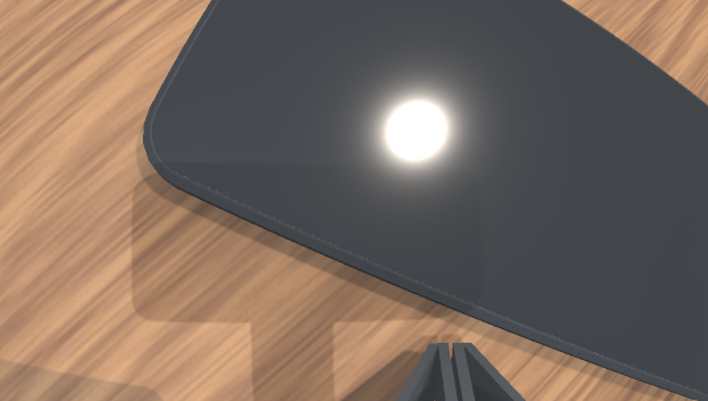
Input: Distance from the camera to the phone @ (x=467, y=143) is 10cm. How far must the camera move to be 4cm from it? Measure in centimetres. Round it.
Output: 6
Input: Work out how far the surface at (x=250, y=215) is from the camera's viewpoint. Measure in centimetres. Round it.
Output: 9
